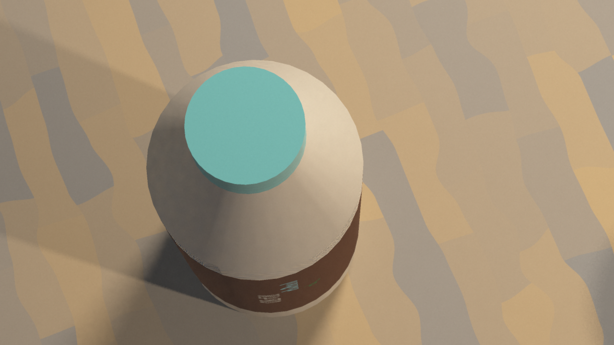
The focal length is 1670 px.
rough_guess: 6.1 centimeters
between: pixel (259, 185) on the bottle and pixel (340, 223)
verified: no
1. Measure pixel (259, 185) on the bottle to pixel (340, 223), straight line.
Around 5 centimeters.
